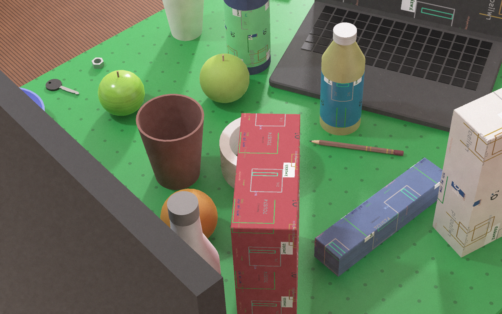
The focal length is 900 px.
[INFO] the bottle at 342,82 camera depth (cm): 116.8
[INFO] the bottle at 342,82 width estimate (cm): 5.6
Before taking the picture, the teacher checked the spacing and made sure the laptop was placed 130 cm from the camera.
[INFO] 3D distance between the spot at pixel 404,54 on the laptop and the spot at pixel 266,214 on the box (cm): 53.2
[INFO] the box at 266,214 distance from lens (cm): 85.3
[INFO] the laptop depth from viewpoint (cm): 130
